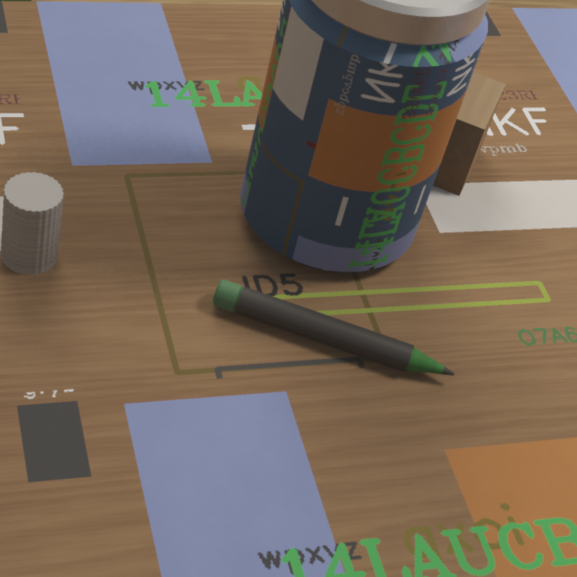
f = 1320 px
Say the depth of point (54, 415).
about 442 mm

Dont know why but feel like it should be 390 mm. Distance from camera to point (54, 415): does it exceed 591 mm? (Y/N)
N

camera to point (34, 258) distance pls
about 480 mm

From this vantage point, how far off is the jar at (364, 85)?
about 448 mm

